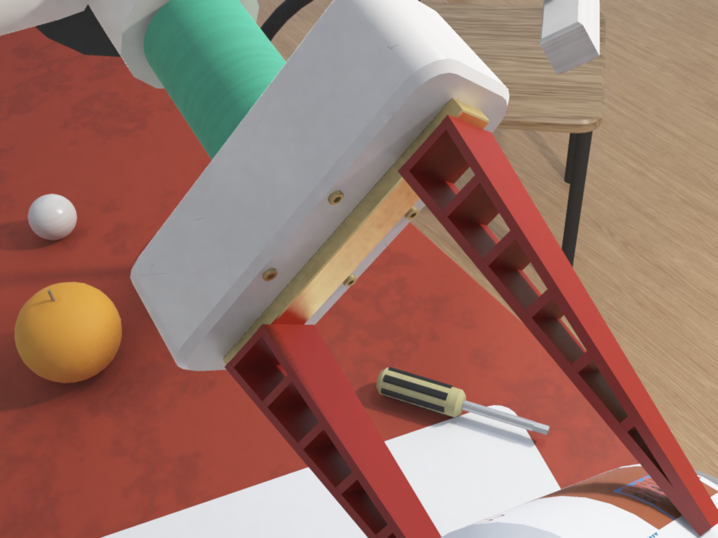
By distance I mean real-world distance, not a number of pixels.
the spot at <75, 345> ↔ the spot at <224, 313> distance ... 352 mm
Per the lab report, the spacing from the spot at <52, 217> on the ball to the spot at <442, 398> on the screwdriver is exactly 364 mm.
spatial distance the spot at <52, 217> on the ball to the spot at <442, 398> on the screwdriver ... 364 mm
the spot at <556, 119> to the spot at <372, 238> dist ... 1305 mm
